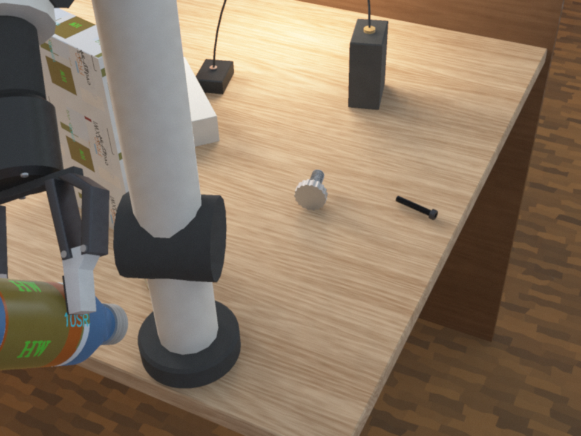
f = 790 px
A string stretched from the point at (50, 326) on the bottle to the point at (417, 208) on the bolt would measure 75.6 cm.
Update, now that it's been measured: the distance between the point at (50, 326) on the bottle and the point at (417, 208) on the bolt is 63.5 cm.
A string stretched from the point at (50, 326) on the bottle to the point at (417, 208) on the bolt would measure 63.5 cm.
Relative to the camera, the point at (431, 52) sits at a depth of 127.8 cm.
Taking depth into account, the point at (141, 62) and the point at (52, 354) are 24.3 cm apart.
